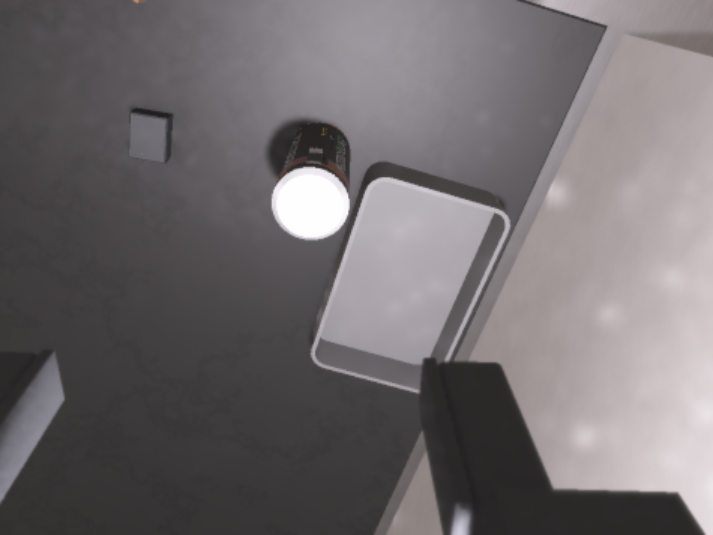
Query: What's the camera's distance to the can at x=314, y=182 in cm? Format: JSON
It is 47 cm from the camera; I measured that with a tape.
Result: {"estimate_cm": 47}
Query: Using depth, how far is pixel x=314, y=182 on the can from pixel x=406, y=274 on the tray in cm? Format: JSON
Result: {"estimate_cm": 24.2}
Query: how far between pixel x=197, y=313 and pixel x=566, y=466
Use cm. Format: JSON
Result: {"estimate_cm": 78.7}
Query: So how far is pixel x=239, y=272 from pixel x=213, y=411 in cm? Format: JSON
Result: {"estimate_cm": 20.7}
